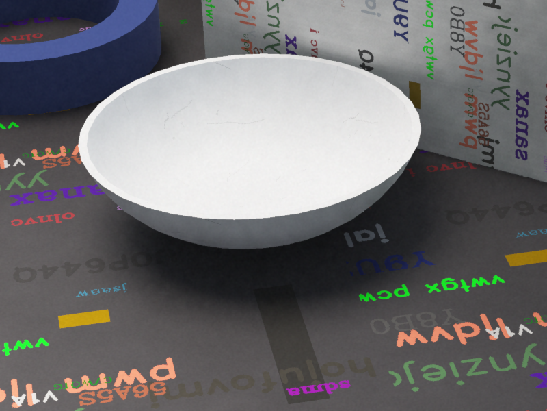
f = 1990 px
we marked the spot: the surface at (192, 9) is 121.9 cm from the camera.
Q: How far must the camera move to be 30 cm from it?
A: Going by the figure you gave, it's 91.9 cm.
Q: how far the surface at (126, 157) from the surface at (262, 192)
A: Straight line: 7.2 cm.
